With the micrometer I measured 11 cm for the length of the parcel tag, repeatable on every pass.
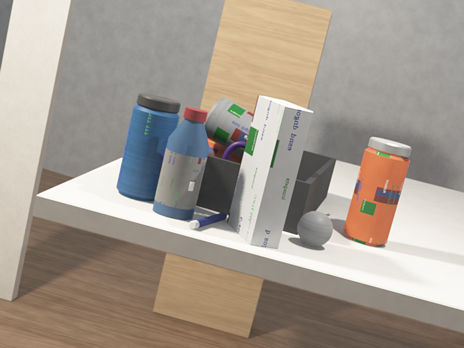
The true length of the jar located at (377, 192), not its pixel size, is 15 cm.
